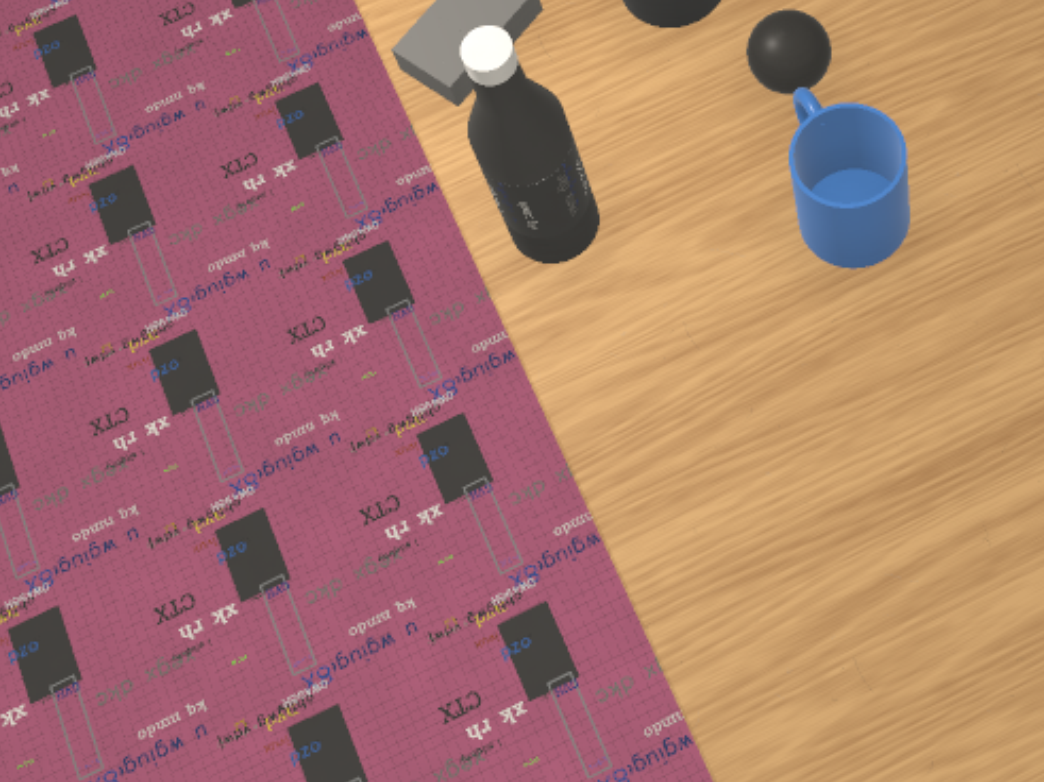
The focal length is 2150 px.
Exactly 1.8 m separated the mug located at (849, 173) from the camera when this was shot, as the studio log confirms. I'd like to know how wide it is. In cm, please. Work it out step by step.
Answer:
Distance from the camera ≈ 180.0 cm (your figure)
Edge pixels: (792, 177), (906, 177)
Size in pixels = 906 - 792 = 114 px
Physical size = distance from the camera * size in pixels / focal length = 180.0 * 114 / 2150 = 9.5 cm
